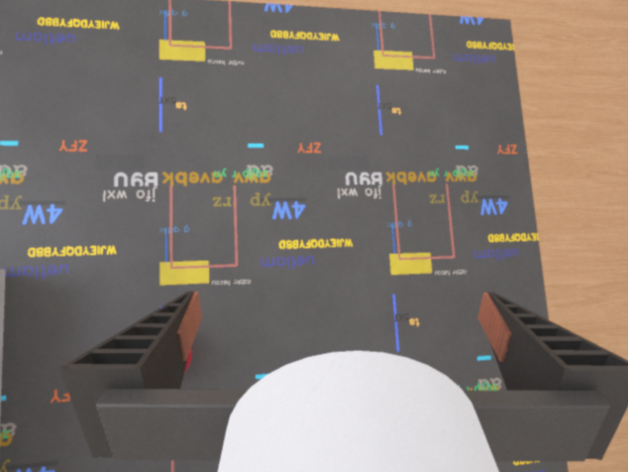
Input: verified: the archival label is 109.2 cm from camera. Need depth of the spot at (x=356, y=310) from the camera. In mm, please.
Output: 391 millimeters
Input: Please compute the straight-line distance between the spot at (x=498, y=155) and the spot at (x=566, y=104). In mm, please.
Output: 1089 millimeters
